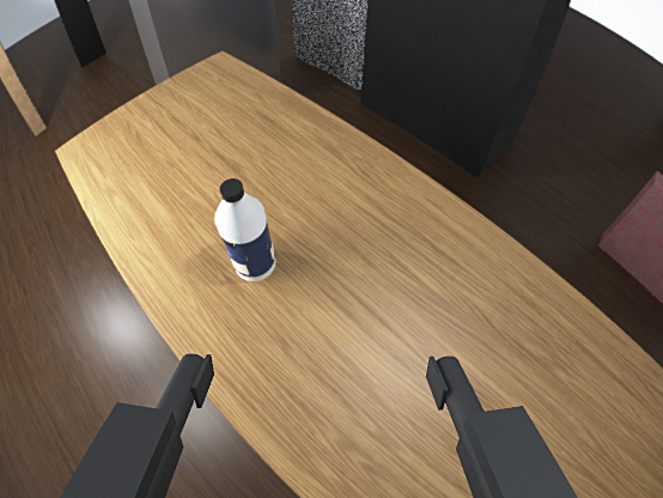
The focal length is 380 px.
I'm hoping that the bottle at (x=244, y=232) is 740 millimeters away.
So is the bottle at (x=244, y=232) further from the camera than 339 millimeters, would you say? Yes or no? Yes.
